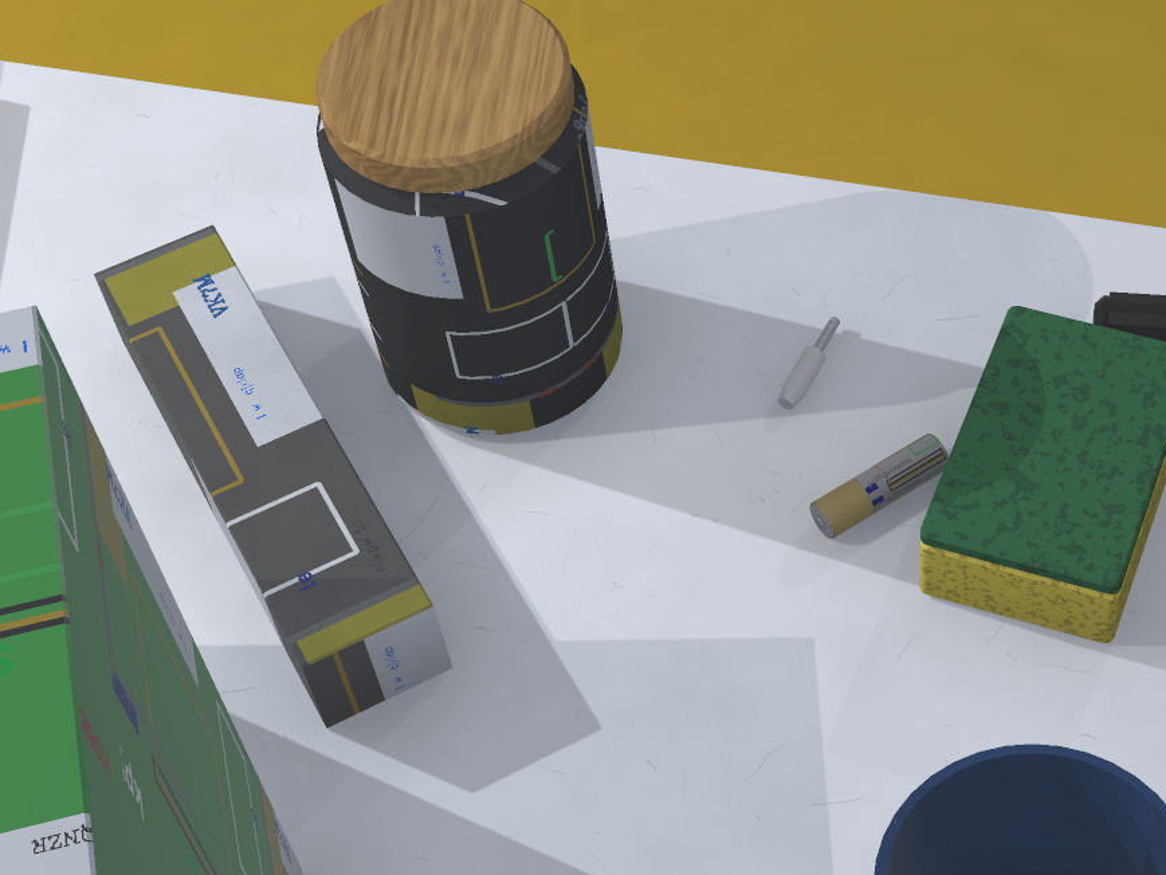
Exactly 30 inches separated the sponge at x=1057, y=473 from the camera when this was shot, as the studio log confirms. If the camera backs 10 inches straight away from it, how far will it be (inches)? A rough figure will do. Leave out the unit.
40

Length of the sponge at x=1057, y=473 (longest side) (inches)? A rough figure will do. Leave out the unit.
4

